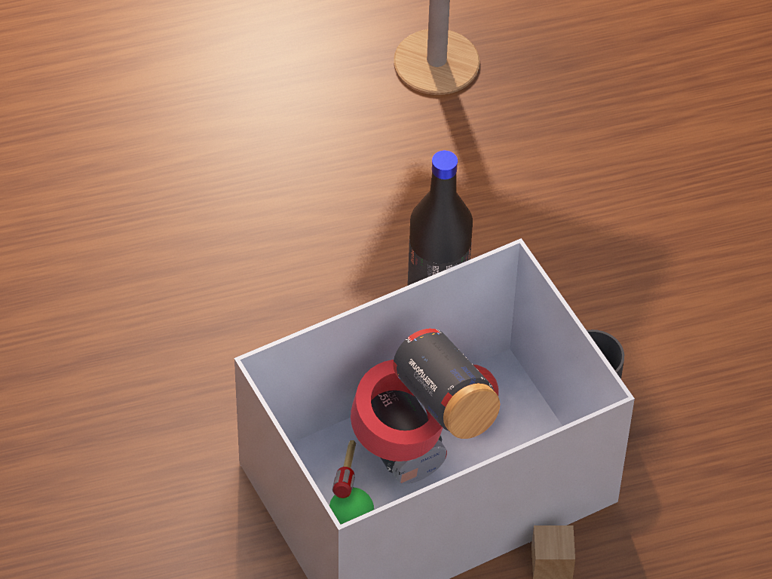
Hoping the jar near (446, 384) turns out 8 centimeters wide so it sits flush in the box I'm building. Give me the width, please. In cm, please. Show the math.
Depth ≈ 309.9 cm
Opposite edges: (423, 405), (469, 362)
Span in the image = √((469 − 423)² + (405 − 362)²) = 63 px
Focal length ≈ 2700 px
Actual span = depth × span in the image / focal length = 309.9 × 63 / 2700 = 7.2 cm
